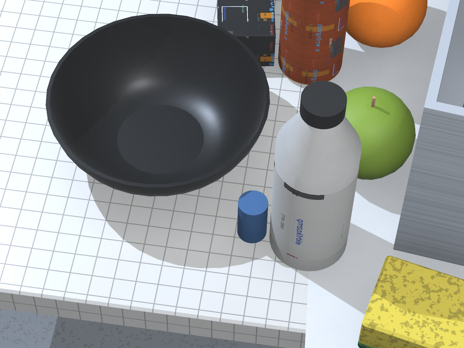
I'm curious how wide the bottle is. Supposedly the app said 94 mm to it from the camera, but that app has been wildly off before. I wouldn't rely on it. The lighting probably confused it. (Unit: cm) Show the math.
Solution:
Depth ≈ 86.1 cm
Edge pixels: (274, 170), (356, 181)
Size in pixels = √((356 - 274)² + (181 - 170)²) = 83 px
Focal length ≈ 1260 px
Physical size = depth · size in pixels / focal length = 86.1 · 83 / 1260 = 5.7 cm
